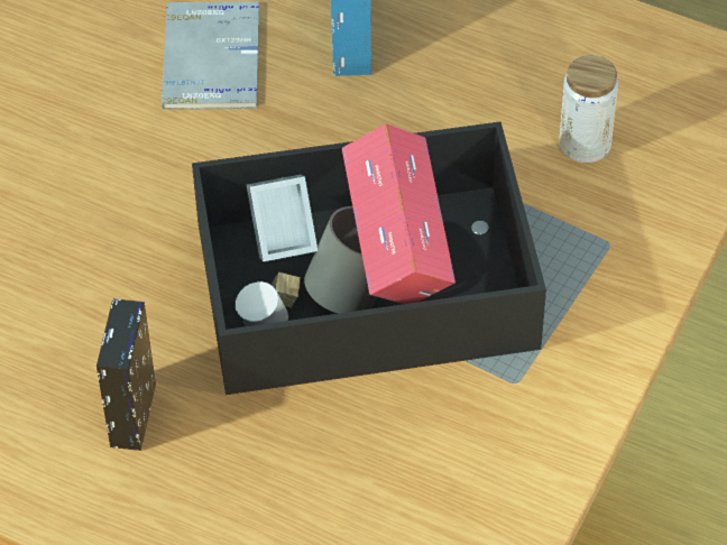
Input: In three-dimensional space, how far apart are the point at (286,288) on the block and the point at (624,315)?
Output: ~41 cm
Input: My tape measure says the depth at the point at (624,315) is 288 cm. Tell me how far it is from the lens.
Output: 288 cm
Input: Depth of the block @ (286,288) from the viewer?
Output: ~286 cm
